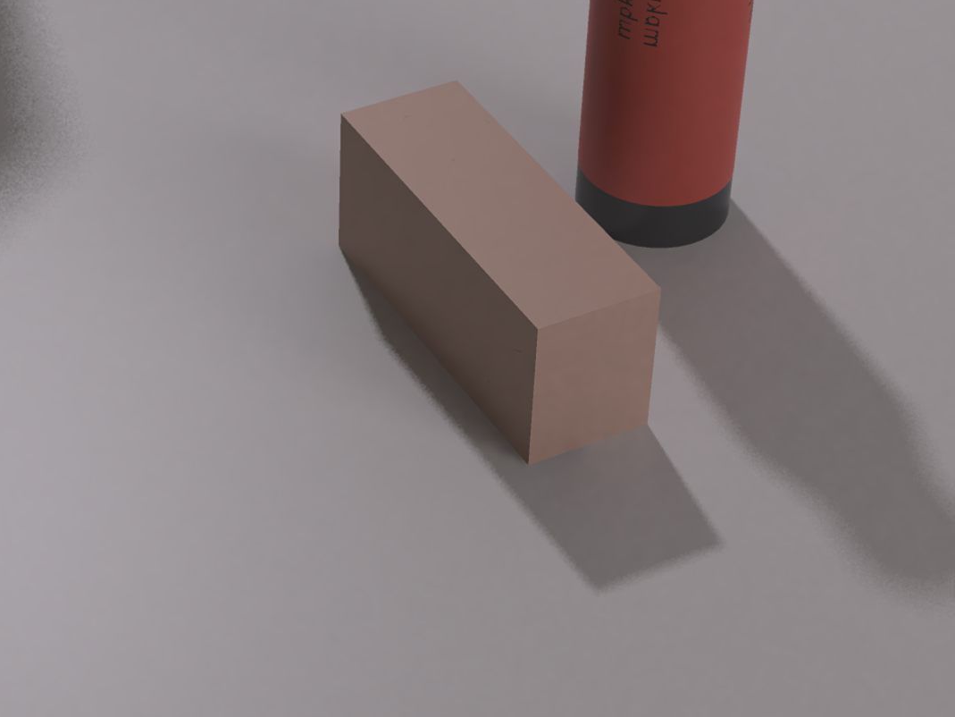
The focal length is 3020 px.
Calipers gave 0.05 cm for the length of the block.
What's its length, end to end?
0.05 cm can't be right. It looks like about 11.9 cm.

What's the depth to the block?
78.1 cm

